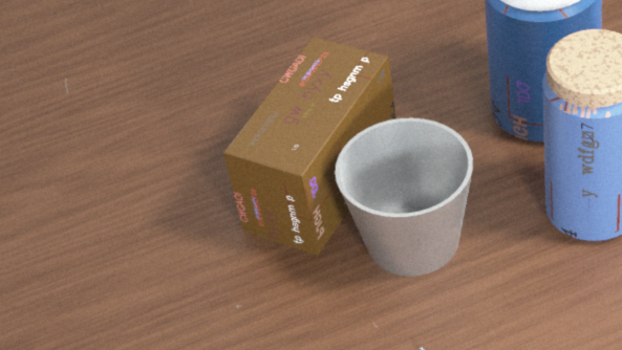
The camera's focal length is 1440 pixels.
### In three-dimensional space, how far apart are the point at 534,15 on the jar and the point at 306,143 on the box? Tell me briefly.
Around 176 millimeters.

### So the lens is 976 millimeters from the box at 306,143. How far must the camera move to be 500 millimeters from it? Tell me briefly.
Going by the figure you gave, it's 476 millimeters.

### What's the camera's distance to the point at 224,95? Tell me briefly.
Depth: 1144 millimeters.

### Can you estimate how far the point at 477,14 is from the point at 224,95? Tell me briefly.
216 millimeters

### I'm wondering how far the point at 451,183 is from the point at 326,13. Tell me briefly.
I get 261 millimeters.

